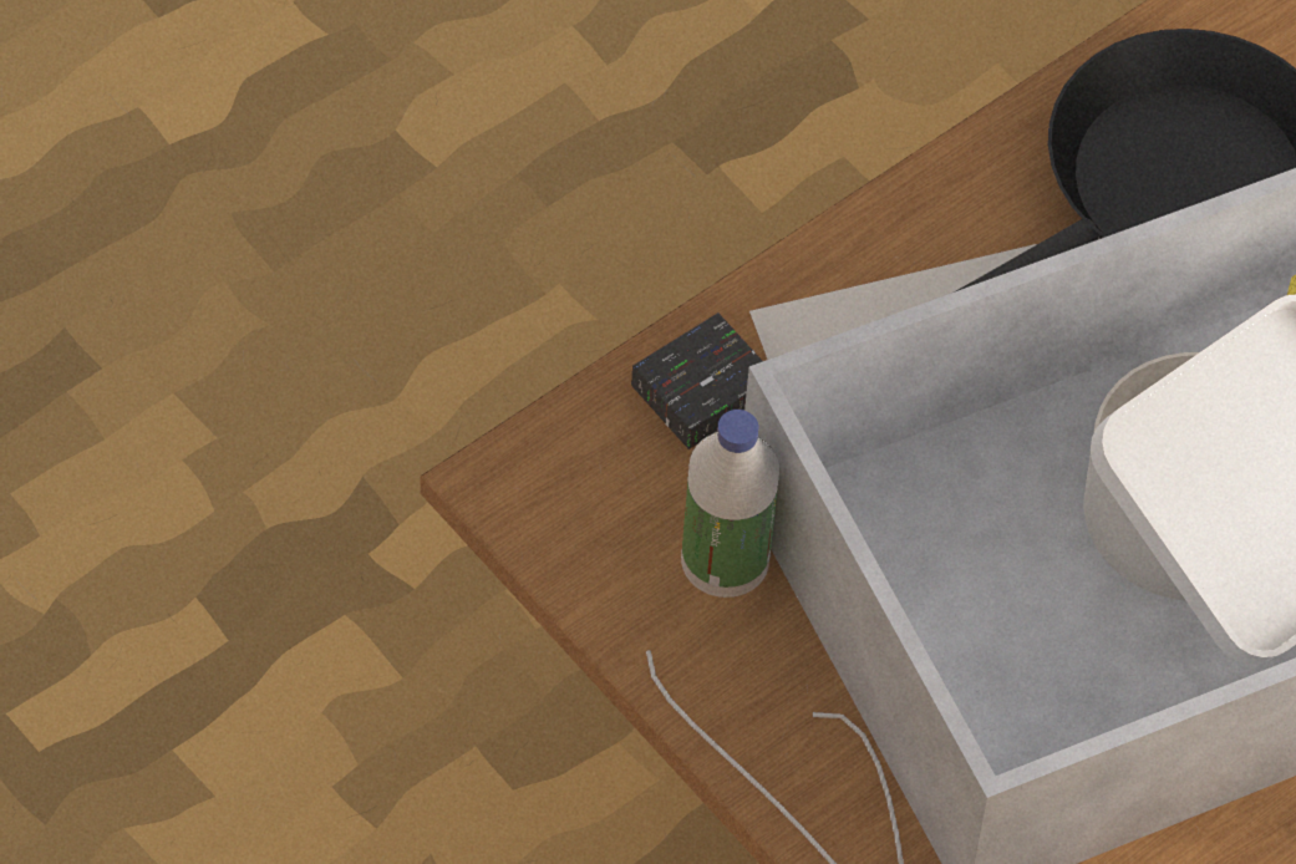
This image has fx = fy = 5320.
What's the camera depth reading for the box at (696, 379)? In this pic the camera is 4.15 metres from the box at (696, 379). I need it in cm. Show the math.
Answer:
Distance ≈ 415.0 cm (your figure)
There's nothing to calculate: the depth is 415.0 cm.
